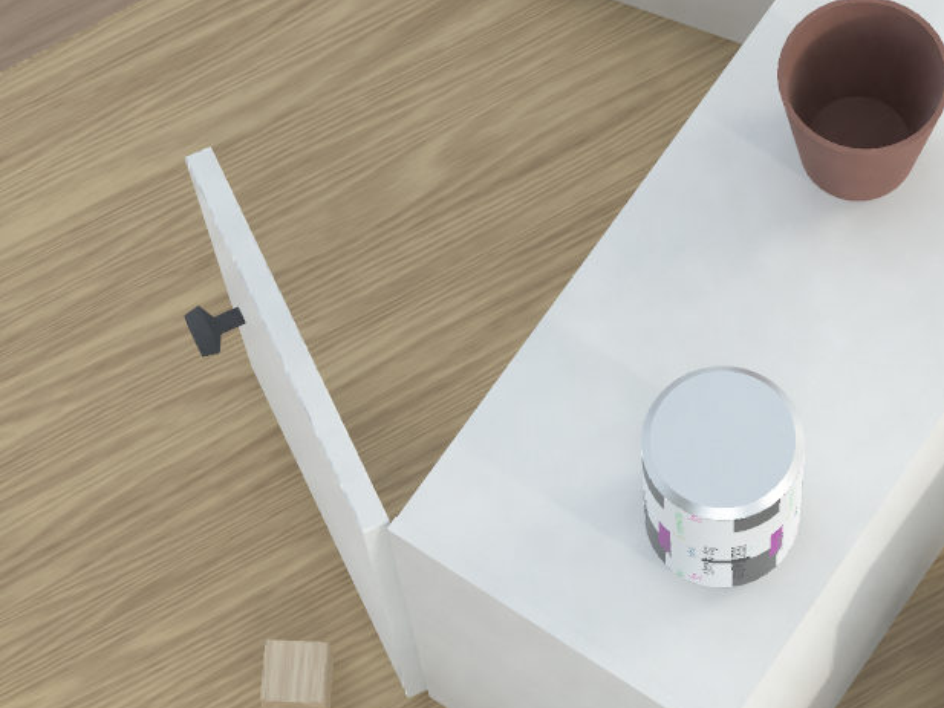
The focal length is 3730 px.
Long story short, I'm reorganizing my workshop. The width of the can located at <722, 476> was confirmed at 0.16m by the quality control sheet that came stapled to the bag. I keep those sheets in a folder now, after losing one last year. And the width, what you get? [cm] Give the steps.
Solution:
Physical span ≈ 16.0 cm, as given
There's nothing to calculate: the width is 16.0 cm.
